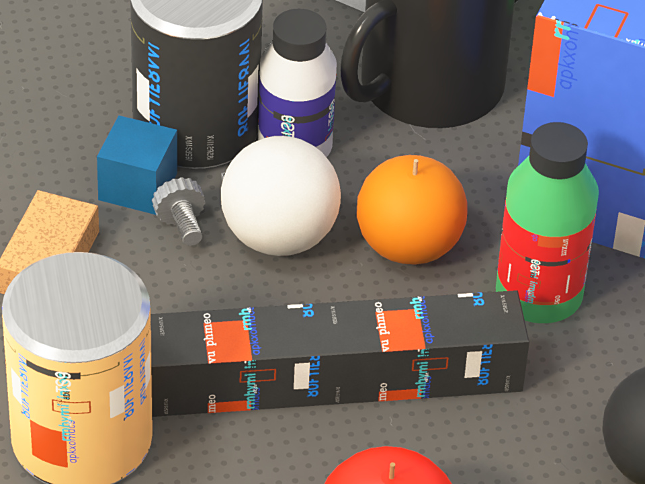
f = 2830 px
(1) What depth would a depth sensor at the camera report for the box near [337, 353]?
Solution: 1.48 m.
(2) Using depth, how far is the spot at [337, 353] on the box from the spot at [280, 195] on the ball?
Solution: 0.1 m.
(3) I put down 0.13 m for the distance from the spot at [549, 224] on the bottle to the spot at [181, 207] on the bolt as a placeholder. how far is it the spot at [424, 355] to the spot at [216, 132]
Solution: 0.2 m.
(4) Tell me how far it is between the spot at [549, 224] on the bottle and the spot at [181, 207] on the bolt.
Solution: 0.22 m.
